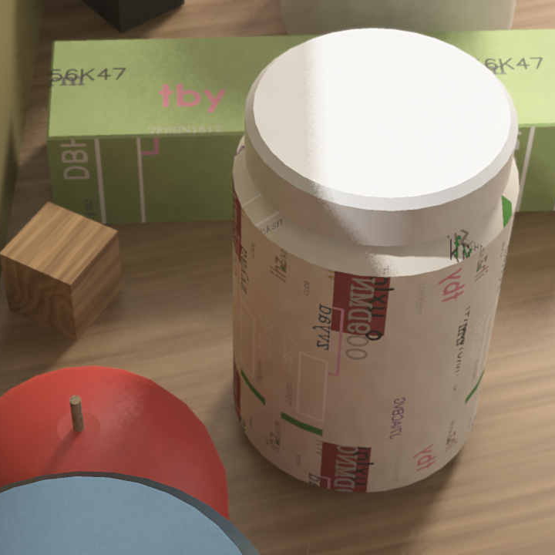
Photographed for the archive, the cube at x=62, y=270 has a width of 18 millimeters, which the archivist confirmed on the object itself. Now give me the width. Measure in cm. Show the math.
Real size ≈ 1.8 cm (given)
There's nothing to calculate: the width is 1.8 cm.
